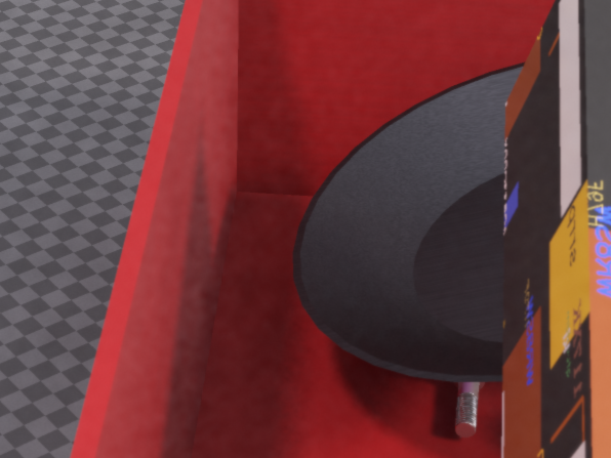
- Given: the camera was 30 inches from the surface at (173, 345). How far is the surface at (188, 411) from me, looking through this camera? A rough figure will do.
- The camera is 33 inches from the surface at (188, 411).
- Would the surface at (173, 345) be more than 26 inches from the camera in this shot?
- Yes.
